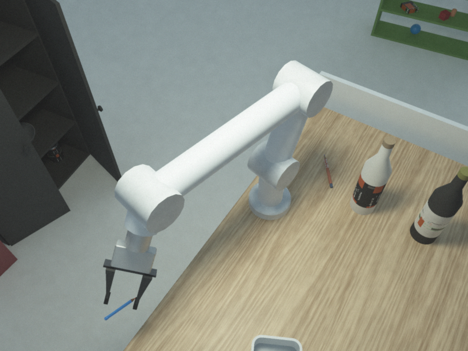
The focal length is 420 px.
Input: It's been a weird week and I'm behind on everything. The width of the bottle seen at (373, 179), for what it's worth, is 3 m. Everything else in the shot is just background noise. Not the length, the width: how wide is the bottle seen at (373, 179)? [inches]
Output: That 3 m doesn't fit this picture. I'd estimate 3 in.
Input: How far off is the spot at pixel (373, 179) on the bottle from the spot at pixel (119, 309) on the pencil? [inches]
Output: 29 in.
